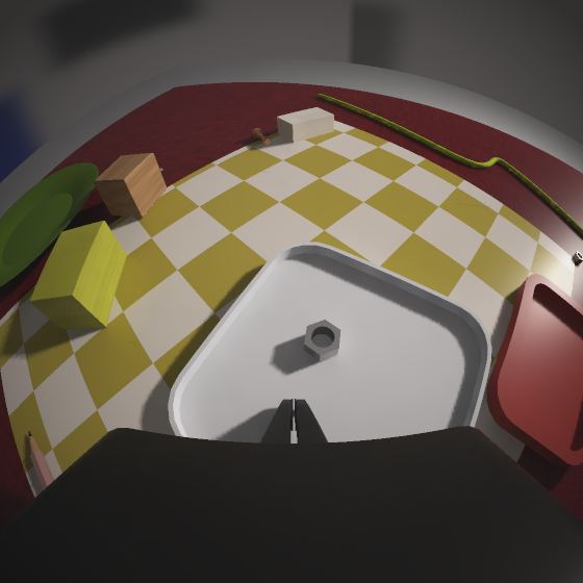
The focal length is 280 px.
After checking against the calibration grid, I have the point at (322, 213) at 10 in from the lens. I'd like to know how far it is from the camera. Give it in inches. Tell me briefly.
That's given as 10 in.
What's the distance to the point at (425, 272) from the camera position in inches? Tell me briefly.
8.4 in.
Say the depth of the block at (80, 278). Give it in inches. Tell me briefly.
6.6 in from the camera.
